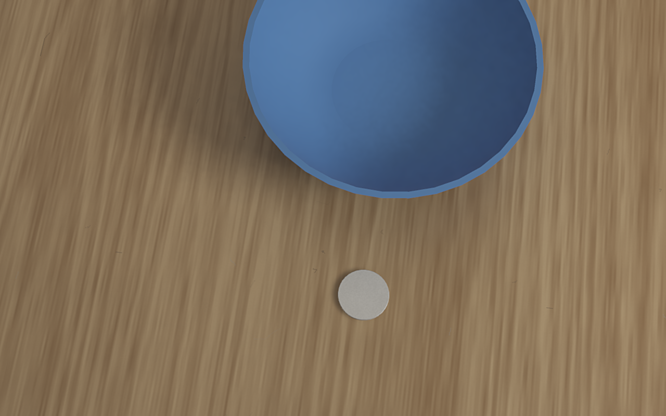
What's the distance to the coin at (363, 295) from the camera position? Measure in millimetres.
453 millimetres
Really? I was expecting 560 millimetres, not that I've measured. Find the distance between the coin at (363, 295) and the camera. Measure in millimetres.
453 millimetres
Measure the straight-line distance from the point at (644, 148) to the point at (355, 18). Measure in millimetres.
156 millimetres
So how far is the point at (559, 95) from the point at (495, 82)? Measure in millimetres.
38 millimetres
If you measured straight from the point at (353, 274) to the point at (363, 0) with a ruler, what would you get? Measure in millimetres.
139 millimetres
